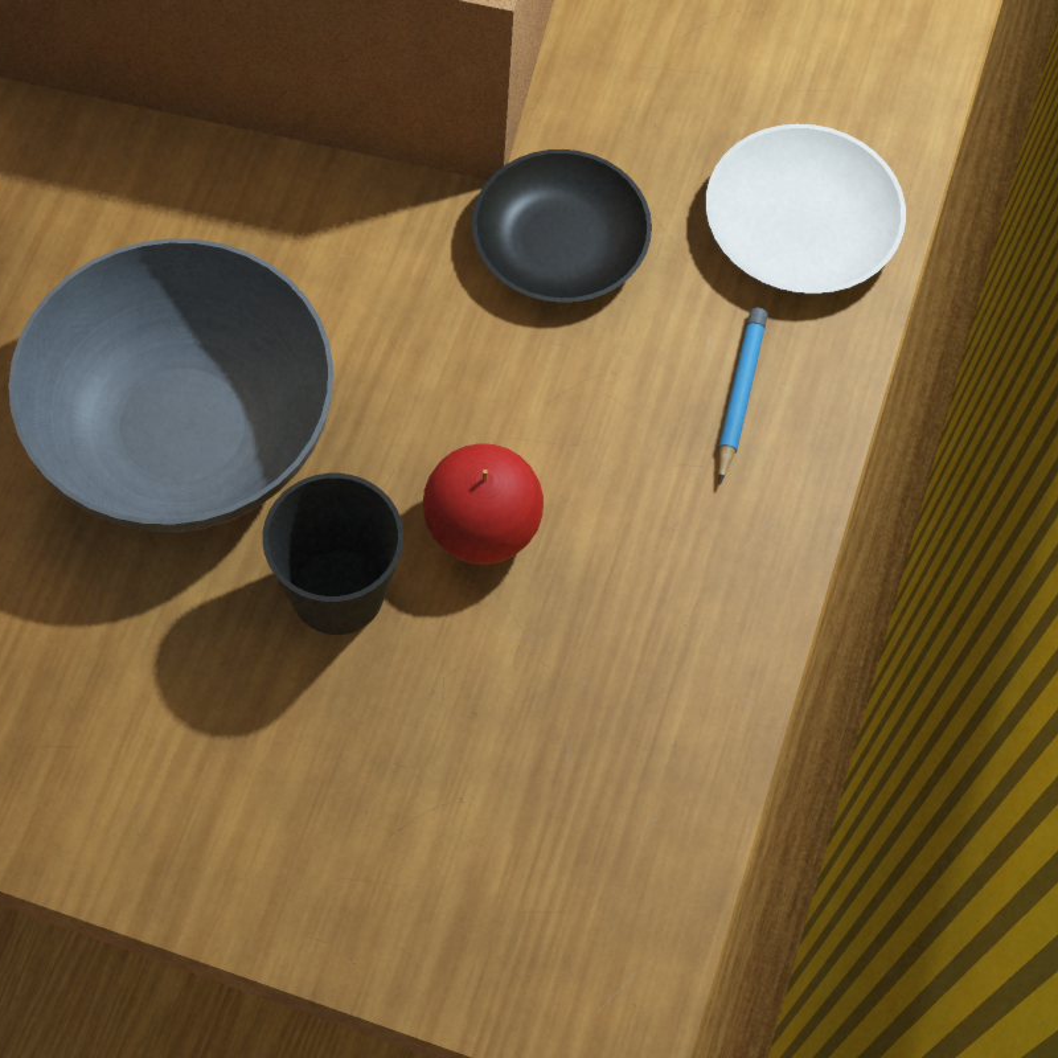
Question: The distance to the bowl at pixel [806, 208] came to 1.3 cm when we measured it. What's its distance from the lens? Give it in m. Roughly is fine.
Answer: I think there's been a mix-up: it looks like 1.3 metres, not 1.3 cm.

